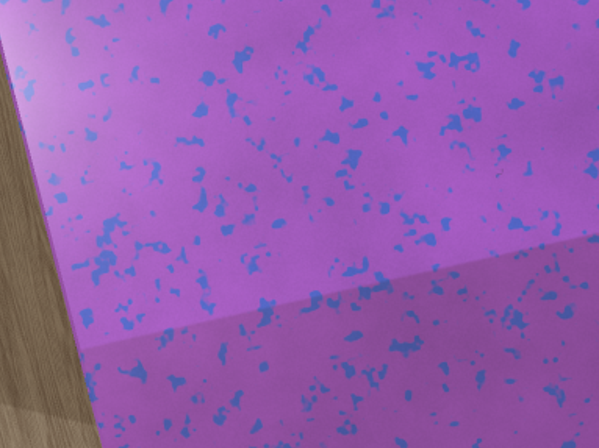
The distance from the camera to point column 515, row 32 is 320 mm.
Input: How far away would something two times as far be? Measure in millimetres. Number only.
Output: 640
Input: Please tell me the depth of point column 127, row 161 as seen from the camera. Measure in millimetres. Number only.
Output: 342
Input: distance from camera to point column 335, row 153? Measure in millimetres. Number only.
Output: 332
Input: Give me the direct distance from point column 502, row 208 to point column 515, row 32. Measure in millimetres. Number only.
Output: 56
